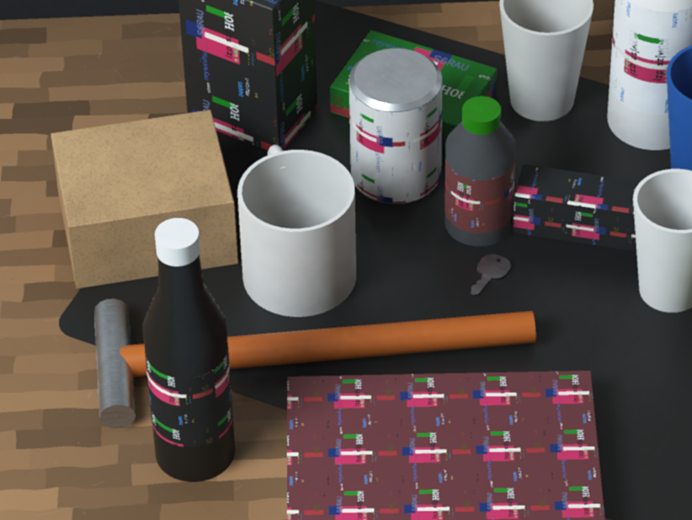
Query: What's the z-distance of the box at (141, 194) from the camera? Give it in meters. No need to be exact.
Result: Looks like 2.2 m.
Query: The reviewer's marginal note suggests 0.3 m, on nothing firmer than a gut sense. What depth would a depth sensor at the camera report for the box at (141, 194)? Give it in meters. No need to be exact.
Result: 2.2 m, roughly.
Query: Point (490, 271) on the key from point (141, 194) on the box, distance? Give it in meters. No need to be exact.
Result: My estimate is 0.3 m.
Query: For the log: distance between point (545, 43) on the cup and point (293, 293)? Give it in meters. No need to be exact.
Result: ~0.3 m
